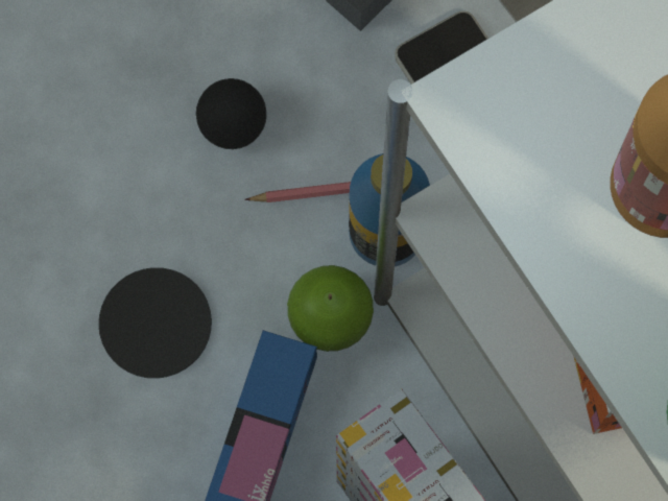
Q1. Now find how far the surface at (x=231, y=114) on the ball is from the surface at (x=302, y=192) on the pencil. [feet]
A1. roughly 0.3 feet

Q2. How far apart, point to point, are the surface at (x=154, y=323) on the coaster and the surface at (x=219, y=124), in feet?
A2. roughly 0.5 feet

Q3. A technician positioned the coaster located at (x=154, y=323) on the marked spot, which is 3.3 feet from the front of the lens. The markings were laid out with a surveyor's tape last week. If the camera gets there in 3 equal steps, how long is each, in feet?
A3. 1.1 feet

